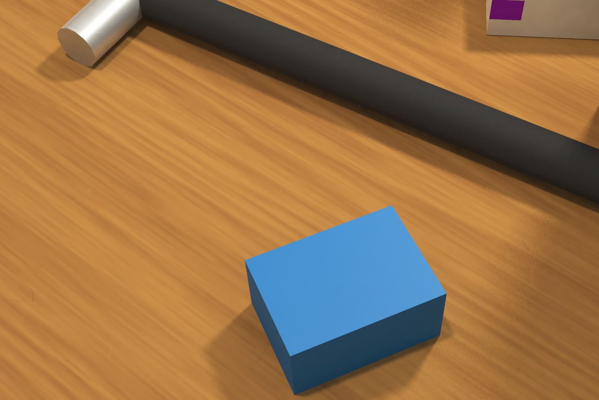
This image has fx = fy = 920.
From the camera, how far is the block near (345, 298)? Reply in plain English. Relative to the camera, the block near (345, 298) sits at a depth of 15.2 inches.
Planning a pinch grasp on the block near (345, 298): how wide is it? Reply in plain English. The width across the block near (345, 298) works out to 3 inches.
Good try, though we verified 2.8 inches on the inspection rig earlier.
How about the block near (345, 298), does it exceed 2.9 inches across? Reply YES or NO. NO.
